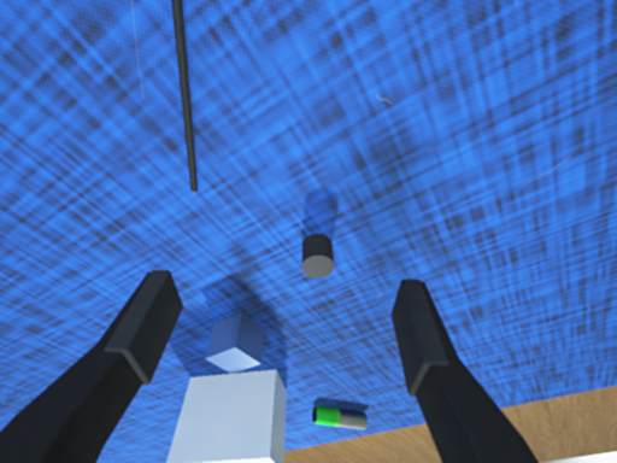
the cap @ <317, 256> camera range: 171mm.
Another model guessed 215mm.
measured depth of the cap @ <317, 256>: 171mm.
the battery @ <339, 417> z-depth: 350mm.
